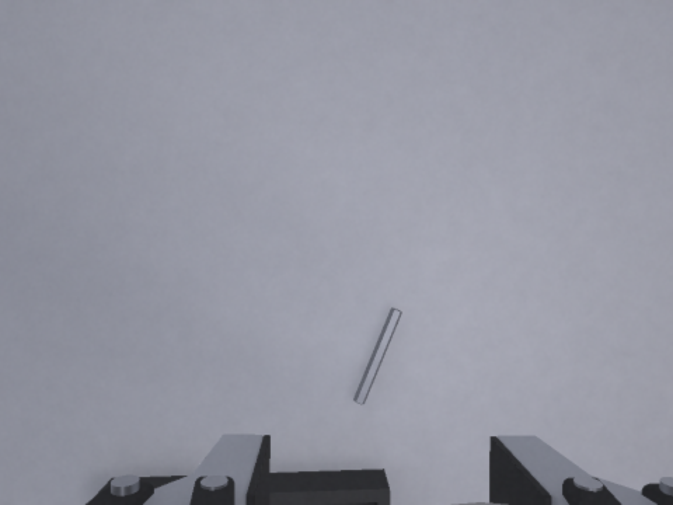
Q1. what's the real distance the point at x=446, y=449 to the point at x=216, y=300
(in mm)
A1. 119 mm.

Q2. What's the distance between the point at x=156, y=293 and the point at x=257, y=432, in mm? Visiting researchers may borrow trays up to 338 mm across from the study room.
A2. 75 mm.

